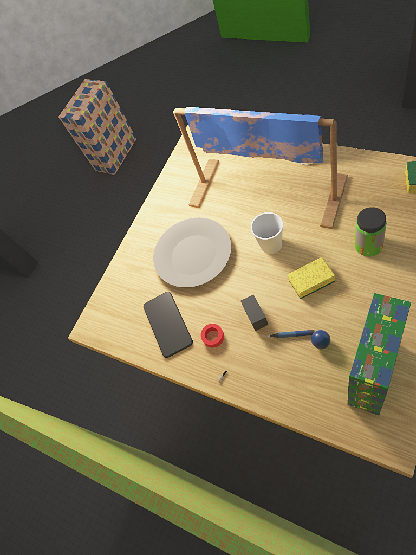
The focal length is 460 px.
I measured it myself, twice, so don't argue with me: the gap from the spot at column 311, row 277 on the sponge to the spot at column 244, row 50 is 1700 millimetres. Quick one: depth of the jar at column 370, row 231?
approximately 723 millimetres

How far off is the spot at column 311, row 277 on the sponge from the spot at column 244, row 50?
1700 millimetres

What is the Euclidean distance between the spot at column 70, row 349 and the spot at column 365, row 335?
approximately 1237 millimetres

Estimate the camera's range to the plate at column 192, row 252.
approximately 881 millimetres

